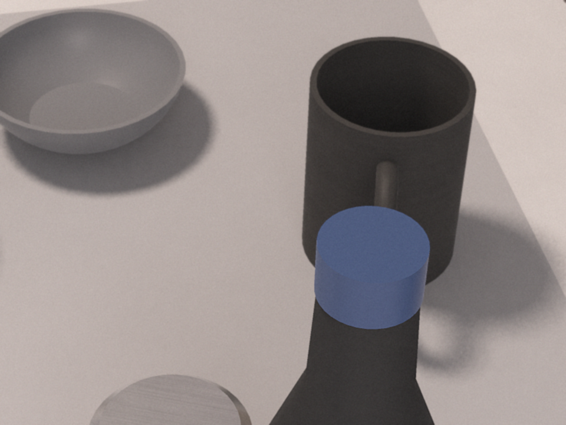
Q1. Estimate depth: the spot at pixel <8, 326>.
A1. 68.1 centimeters

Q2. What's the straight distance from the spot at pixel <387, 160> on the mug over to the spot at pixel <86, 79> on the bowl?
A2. 23.4 centimeters

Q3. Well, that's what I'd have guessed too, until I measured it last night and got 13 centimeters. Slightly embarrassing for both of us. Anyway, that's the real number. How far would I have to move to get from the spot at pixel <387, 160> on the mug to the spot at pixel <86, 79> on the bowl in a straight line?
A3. 13 centimeters

